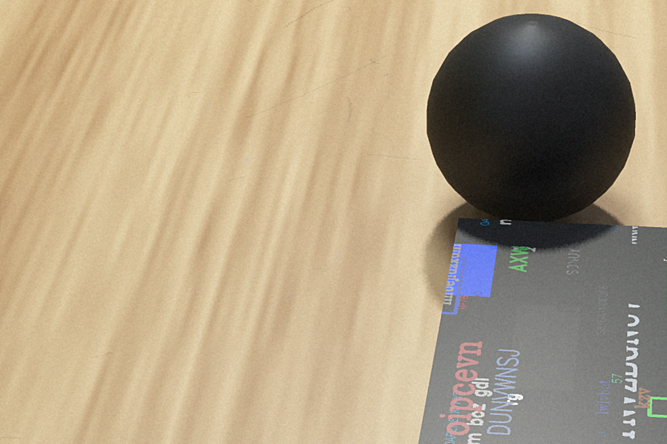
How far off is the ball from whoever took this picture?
453 mm
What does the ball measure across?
42 mm
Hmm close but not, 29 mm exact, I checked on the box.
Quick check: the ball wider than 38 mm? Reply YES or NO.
NO
